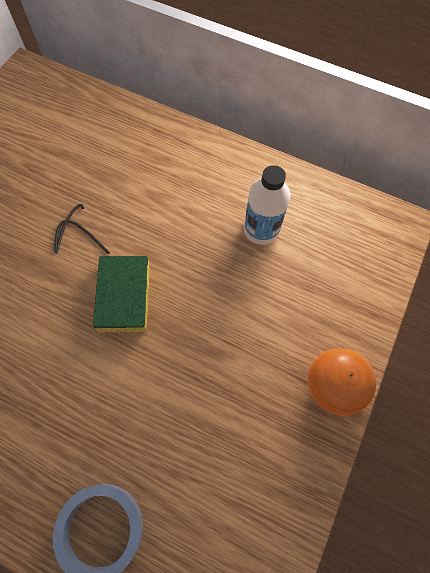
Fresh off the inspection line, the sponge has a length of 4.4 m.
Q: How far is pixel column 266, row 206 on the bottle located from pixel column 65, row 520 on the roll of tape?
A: 17.9 inches
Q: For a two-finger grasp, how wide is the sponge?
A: 2.9 inches
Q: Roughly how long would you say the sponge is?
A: Roughly 4.4 inches. The 4.4 m figure must have the wrong number or unit.
